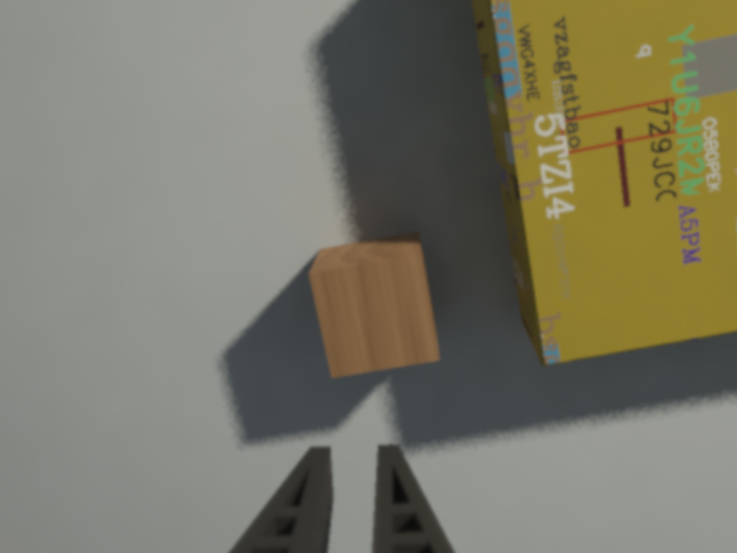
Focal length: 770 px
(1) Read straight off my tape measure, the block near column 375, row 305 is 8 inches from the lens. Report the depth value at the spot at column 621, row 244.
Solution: 7.4 inches
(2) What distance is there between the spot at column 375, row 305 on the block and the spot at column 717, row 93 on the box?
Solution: 3.8 inches
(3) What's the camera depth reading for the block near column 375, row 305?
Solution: 8 inches
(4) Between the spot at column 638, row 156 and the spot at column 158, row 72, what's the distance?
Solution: 5.2 inches
